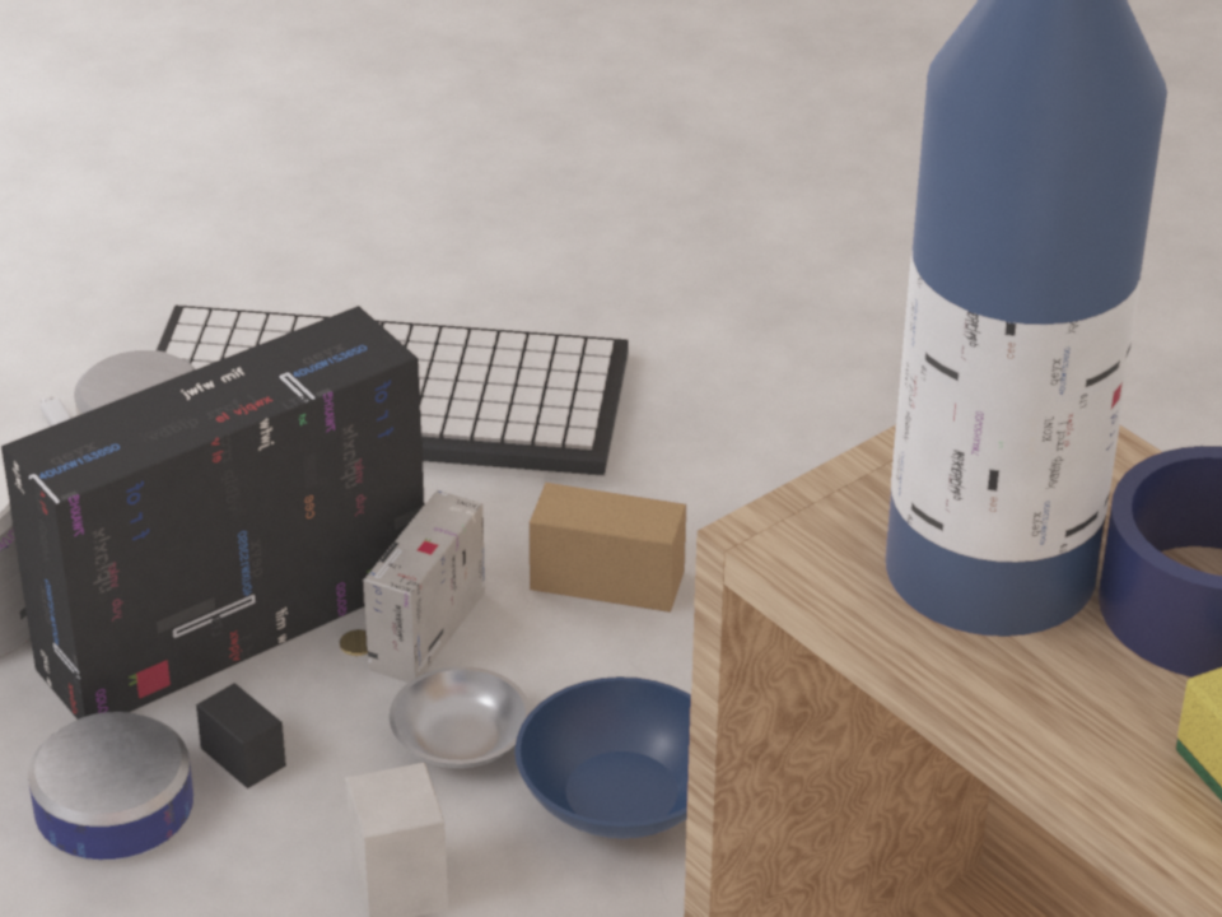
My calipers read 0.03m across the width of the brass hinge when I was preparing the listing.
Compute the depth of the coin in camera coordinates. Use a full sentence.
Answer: The range from the camera to the coin is 1.66m.
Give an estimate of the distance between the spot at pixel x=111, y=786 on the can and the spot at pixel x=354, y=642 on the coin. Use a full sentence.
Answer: Measured point to point, the spot at pixel x=111, y=786 on the can and the spot at pixel x=354, y=642 on the coin are 0.19m apart.
